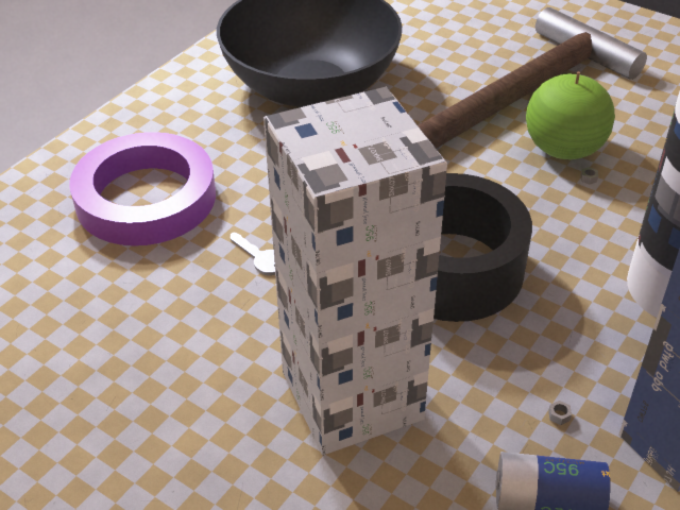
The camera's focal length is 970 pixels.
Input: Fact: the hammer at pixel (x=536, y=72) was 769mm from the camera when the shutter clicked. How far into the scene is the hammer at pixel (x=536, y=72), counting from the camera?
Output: 769mm.
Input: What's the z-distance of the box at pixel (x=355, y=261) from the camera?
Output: 440mm.
